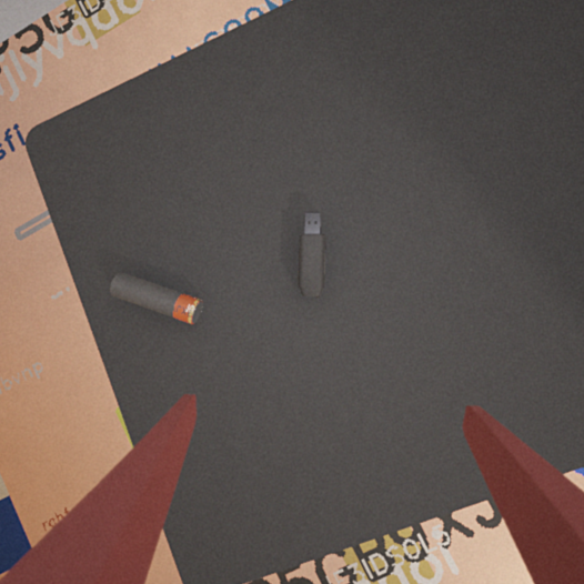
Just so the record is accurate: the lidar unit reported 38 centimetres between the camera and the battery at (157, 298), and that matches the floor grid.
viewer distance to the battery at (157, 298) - 38 centimetres
